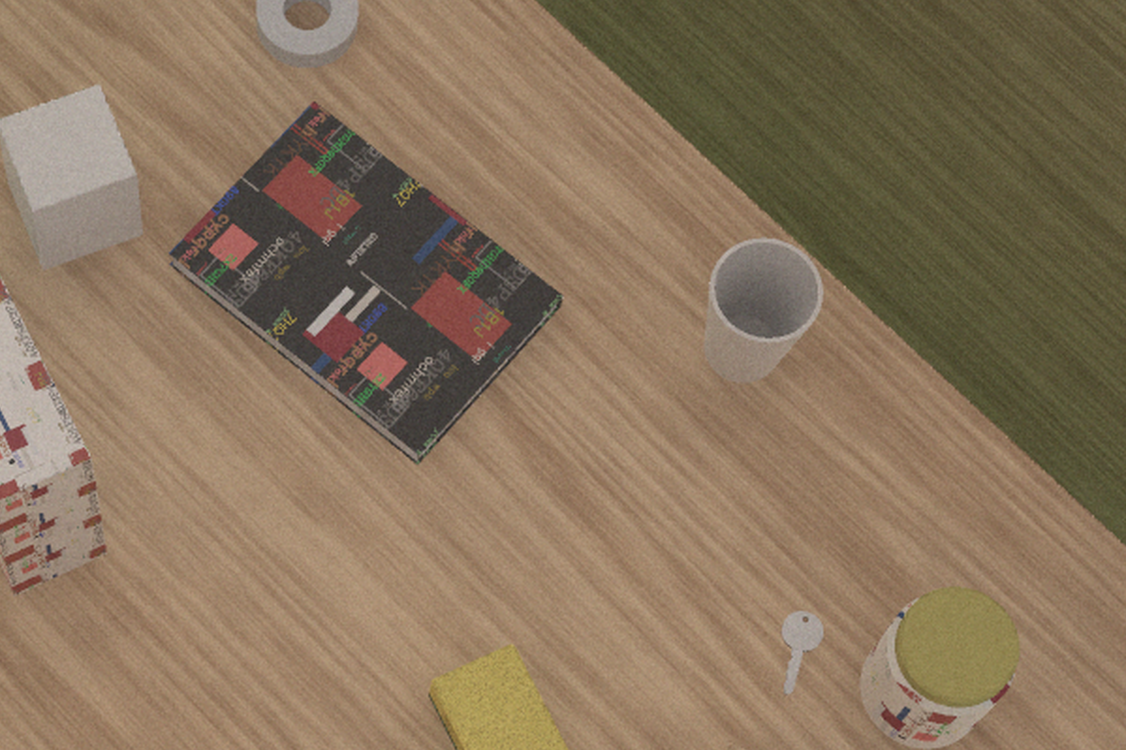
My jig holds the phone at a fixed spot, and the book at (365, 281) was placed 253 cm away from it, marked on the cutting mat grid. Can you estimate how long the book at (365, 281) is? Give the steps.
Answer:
Distance: about 253.0 cm, as given
Opposite edges: (241, 179), (491, 381)
Apparent size = sqrt((491 - 241)^2 + (381 - 179)^2) = 321 px
Focal length: about 2880 px
True size = distance * apparent size / focal length = 253.0 * 321 / 2880 = 28.2 cm
